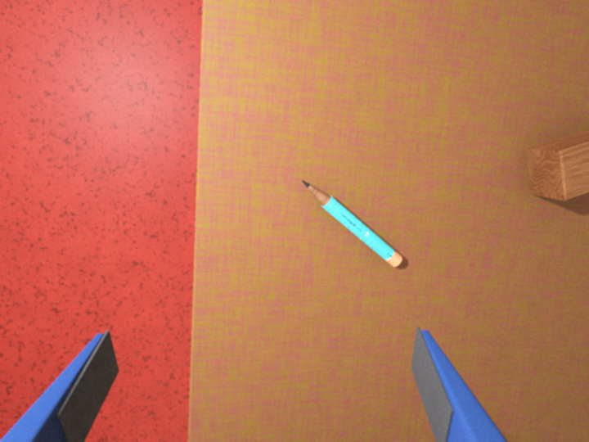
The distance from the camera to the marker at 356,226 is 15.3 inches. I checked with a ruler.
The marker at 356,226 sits 15.3 inches from the camera.
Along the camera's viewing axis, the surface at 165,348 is 44.4 inches out.
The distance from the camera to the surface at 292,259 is 15.6 inches.
